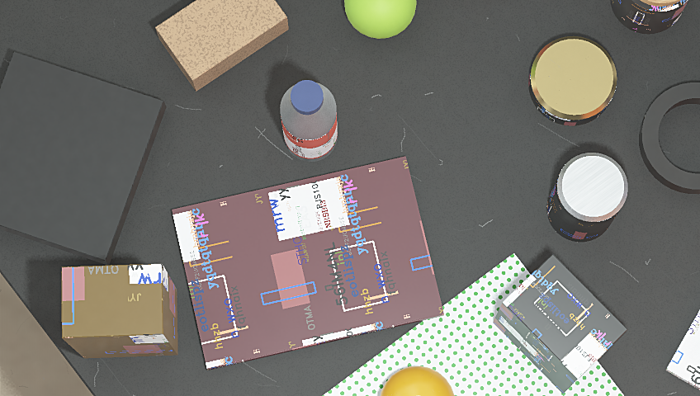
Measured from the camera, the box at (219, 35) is 2.1 m away.
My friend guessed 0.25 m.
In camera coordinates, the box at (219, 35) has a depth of 2.1 m.
